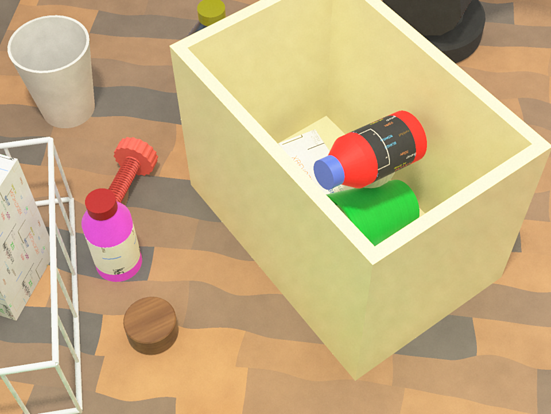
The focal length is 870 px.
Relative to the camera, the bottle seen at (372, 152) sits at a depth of 80.8 cm.
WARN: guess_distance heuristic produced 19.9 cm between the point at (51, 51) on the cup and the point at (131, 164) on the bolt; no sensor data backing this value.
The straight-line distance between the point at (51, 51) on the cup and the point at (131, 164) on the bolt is 18.4 cm.
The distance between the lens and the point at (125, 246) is 88.5 cm.
